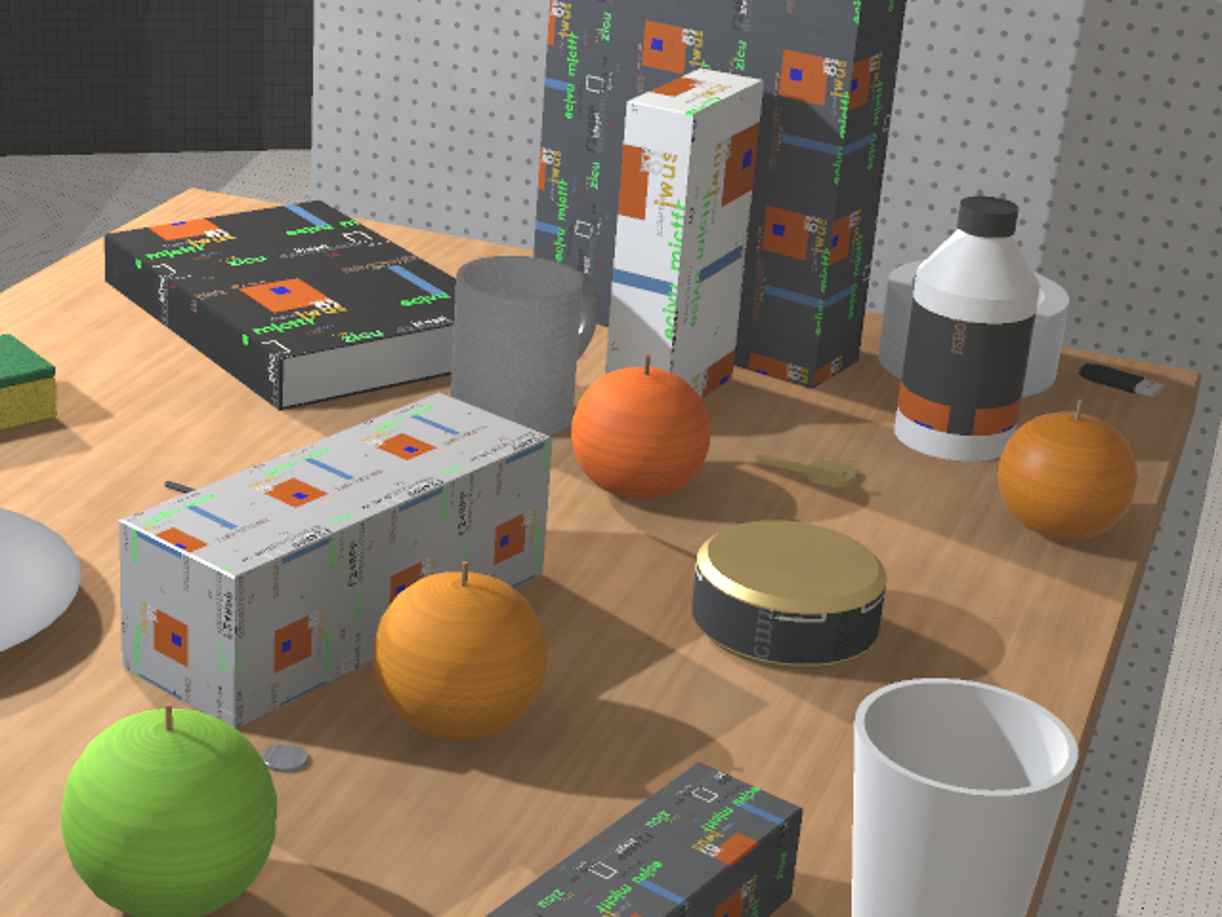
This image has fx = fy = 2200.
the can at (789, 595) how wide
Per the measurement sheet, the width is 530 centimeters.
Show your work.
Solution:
530 centimeters can't be right, so I'll go by the picture.
Depth ≈ 97.7 cm
Edges: (694, 585), (882, 604)
Size in the image = √((882 − 694)² + (604 − 585)²) = 189 px
Physical size = depth × size in the image ÷ focal length = 97.7 × 189 ÷ 2200 = 8.4 cm
